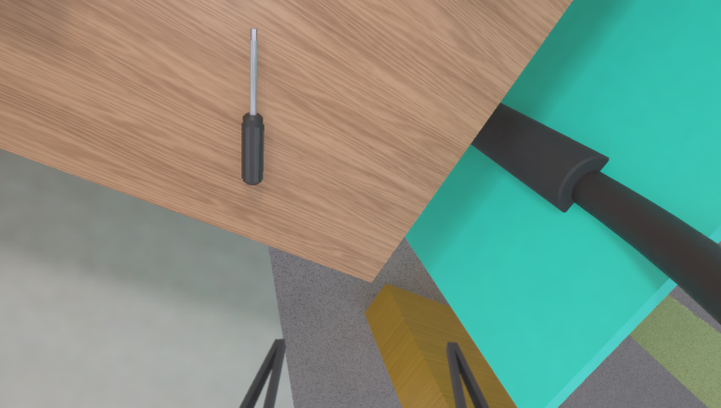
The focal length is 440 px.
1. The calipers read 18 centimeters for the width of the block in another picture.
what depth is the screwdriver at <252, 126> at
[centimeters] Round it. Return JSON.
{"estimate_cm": 42}
